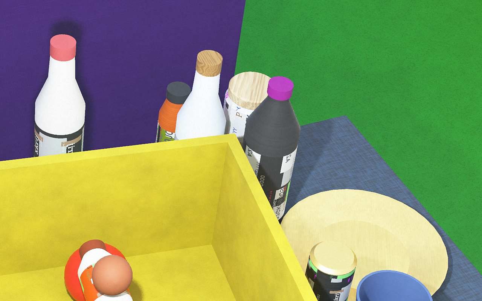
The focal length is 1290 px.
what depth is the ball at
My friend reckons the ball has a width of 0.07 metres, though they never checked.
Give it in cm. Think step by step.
True span ≈ 4.2 cm
Endpoints: (93, 284), (130, 266)
Apparent span = √((130 - 93)² + (284 - 266)²) = 41 px
Distance from the camera = focal length · true span / apparent span = 1290 · 4.2 / 41 = 132.1 cm
